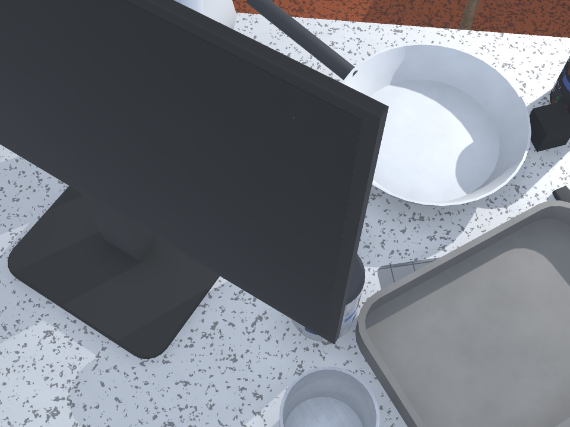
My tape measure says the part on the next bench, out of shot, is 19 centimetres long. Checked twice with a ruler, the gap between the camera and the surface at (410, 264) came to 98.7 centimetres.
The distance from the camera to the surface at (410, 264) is 98.7 centimetres.
